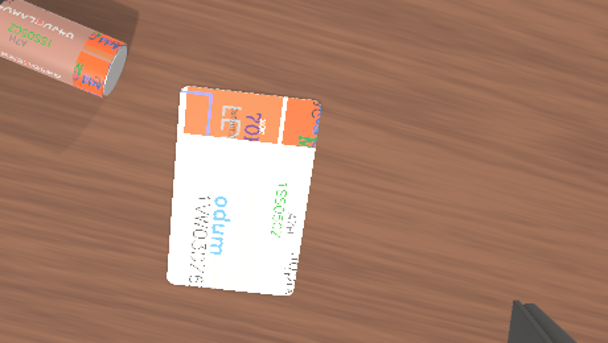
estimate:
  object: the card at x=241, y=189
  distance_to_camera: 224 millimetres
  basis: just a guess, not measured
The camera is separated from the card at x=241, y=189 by 193 millimetres.
